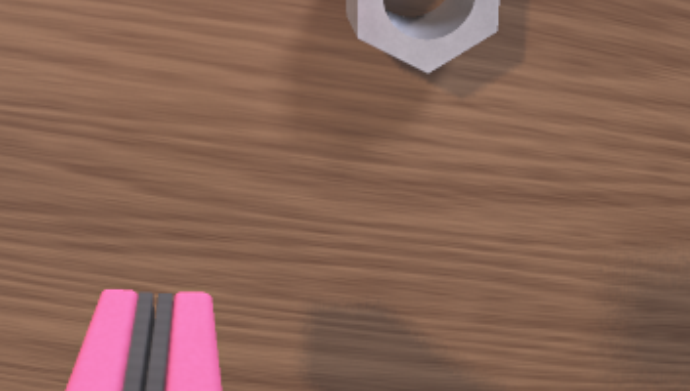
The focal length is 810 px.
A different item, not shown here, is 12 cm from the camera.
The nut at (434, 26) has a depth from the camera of 15 cm.
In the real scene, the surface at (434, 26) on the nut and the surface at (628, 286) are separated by 9 cm, point to point.
